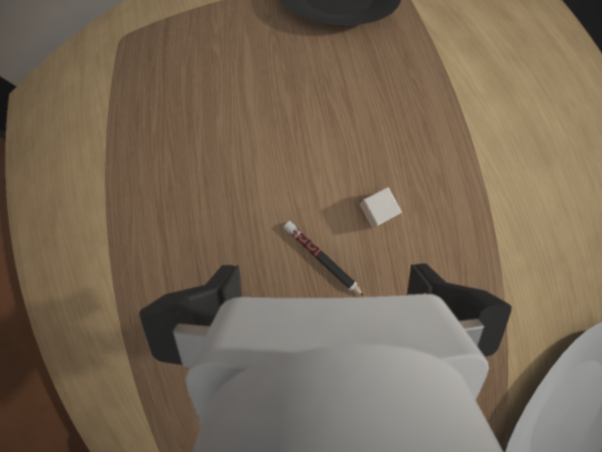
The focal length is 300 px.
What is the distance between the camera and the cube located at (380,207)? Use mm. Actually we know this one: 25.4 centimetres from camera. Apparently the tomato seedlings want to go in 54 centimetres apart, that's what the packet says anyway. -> 254 millimeters
